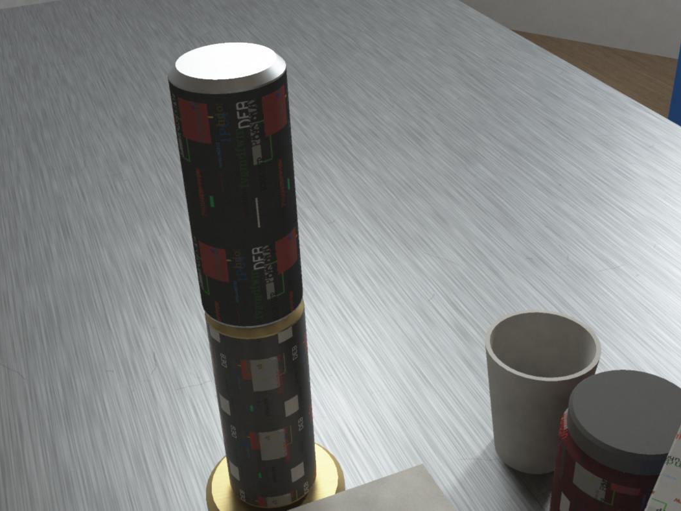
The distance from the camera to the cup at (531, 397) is 54.7cm.
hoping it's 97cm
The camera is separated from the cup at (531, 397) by 54.7cm.
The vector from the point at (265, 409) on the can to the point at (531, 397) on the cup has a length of 16.8cm.
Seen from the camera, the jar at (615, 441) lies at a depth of 47.5cm.
